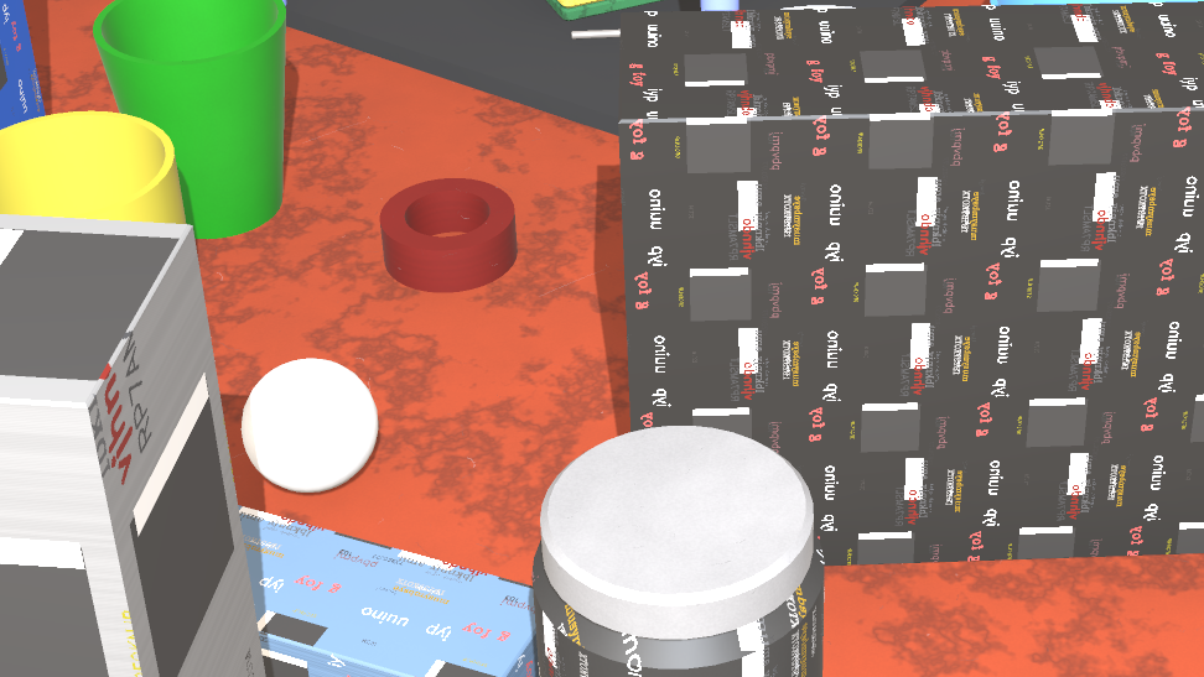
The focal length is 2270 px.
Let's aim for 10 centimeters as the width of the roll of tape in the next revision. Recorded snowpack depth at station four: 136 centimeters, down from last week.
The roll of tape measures 5 centimeters across.
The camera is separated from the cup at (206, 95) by 83 centimeters.
